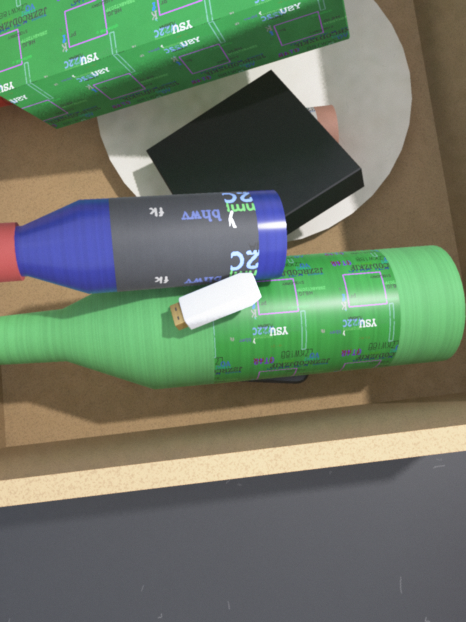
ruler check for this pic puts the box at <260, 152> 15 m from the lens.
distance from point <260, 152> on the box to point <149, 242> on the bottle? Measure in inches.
5.7 inches
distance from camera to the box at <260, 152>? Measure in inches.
That 15 m doesn't fit this picture. I'd estimate 15 inches.
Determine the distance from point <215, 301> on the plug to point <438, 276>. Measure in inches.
5.5 inches
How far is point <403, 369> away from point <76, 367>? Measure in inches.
10.3 inches
